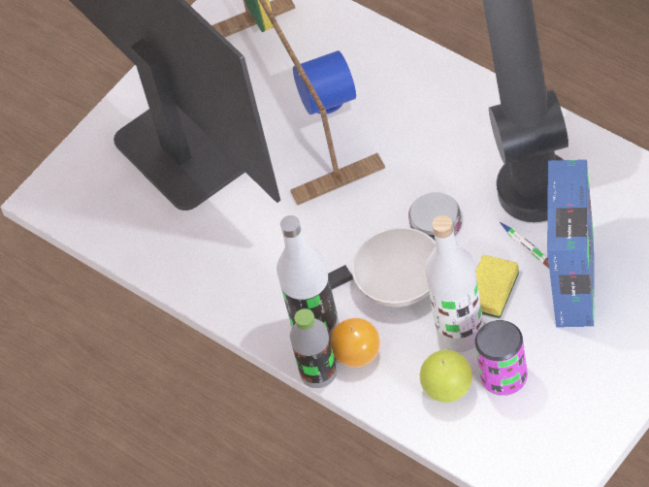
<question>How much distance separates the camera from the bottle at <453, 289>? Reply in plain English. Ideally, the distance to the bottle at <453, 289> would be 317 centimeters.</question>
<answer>Measured from the camera, the bottle at <453, 289> is 399 centimeters away.</answer>
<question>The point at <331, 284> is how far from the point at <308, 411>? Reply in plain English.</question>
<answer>The straight-line distance between the point at <308, 411> and the point at <331, 284> is 103 centimeters.</answer>
